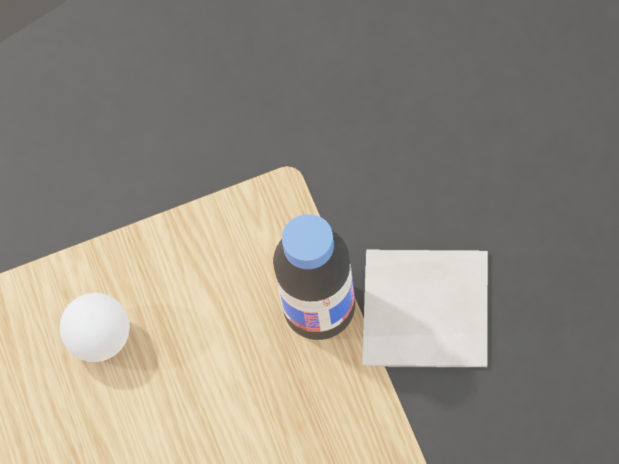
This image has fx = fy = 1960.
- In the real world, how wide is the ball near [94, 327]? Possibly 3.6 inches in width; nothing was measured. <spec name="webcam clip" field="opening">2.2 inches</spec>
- 1.7 inches
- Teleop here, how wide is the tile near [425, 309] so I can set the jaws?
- 3.1 inches
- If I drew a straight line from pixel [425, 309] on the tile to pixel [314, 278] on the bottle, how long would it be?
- 4.2 inches
